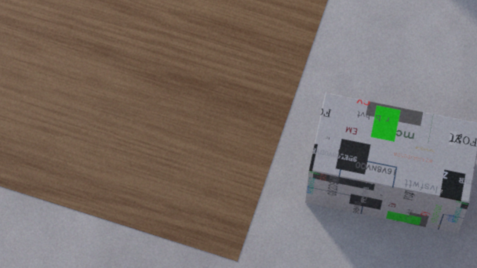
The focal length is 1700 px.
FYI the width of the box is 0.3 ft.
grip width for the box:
0.3 ft
